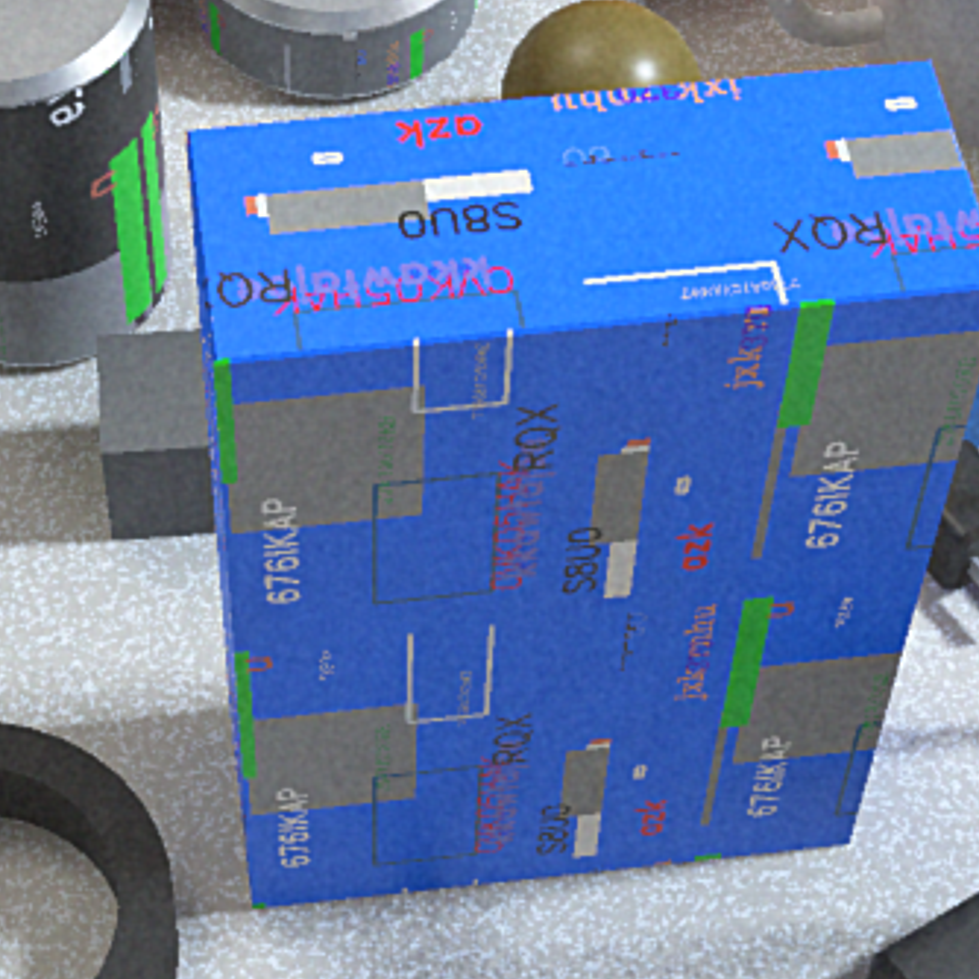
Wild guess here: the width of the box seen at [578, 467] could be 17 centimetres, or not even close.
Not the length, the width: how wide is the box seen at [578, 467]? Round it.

15 centimetres

